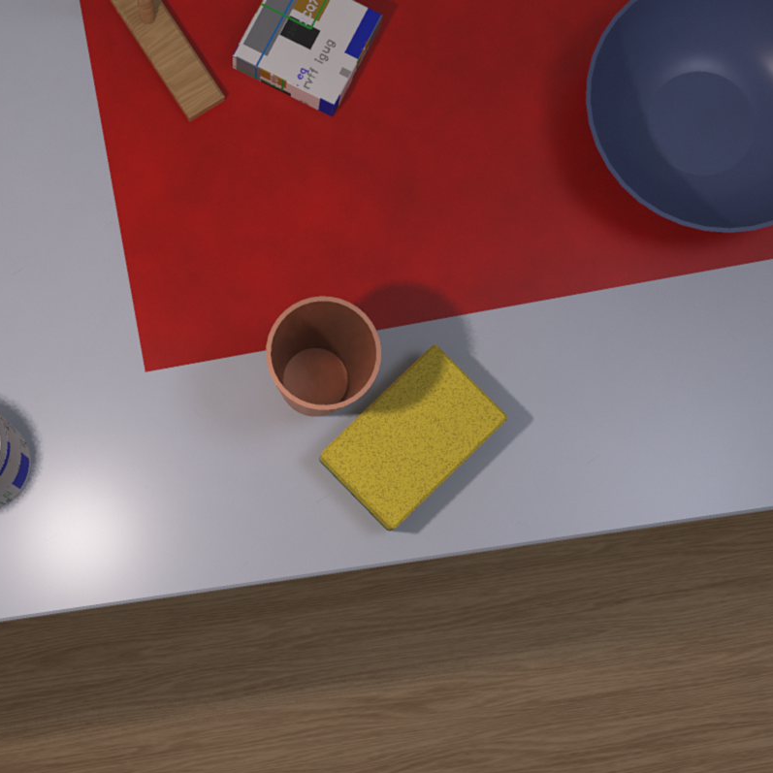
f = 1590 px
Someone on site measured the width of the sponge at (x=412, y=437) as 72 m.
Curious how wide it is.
About 72 millimetres, going by the photo. Is 72 m a typo?
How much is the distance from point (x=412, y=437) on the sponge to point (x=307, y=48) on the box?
About 290 millimetres.
